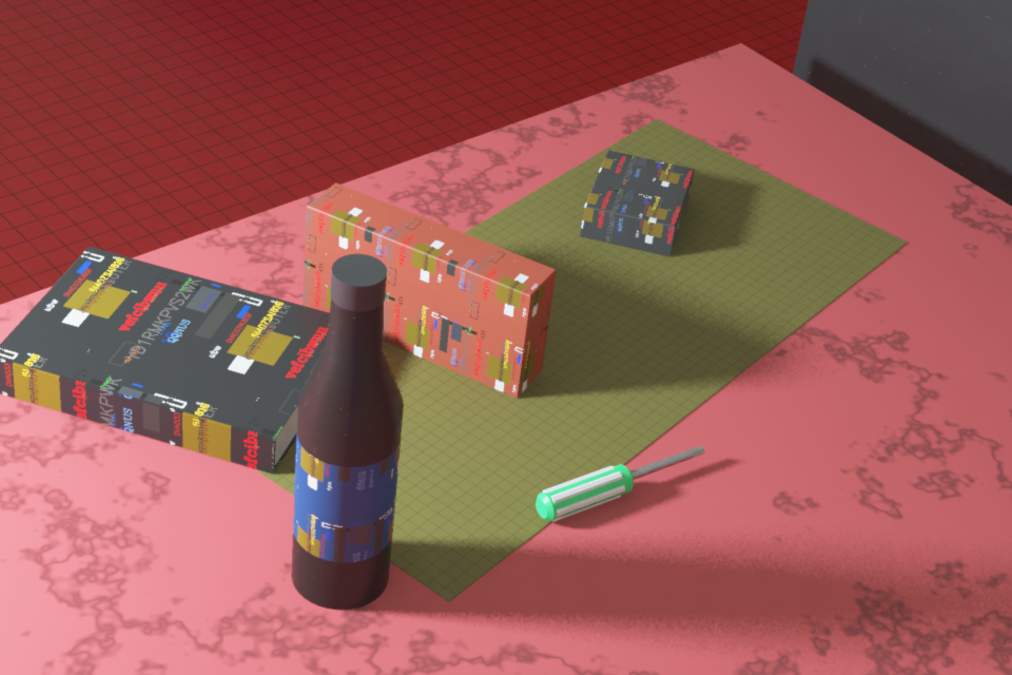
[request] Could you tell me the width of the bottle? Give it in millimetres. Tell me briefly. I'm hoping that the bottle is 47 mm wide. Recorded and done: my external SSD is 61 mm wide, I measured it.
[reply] 58 mm, roughly.
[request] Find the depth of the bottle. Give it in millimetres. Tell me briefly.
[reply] Its depth is about 1049 mm.
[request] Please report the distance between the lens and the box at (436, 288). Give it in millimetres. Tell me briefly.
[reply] 1285 mm from the camera.
